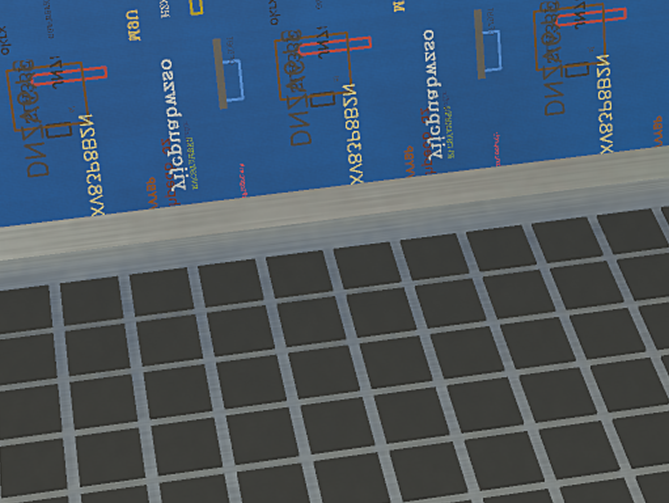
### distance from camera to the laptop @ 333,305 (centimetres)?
46.1 cm

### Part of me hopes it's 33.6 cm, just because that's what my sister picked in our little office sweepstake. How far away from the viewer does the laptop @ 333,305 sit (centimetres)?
46.1 cm

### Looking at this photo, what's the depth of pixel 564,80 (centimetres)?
48.9 cm

